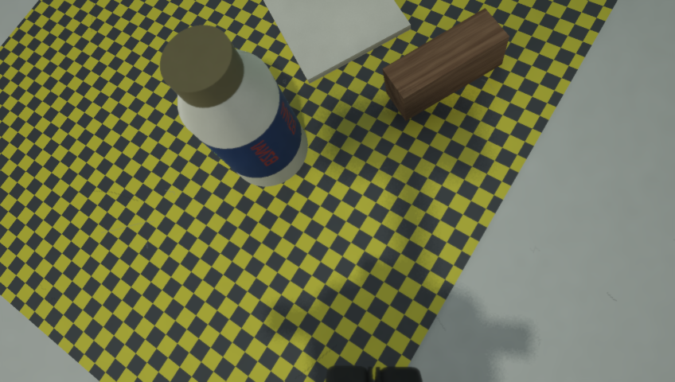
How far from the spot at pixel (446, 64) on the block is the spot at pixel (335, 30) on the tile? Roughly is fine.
8 centimeters
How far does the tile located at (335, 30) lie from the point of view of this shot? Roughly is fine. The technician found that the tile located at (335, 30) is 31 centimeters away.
31 centimeters
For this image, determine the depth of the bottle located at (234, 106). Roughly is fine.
21 centimeters
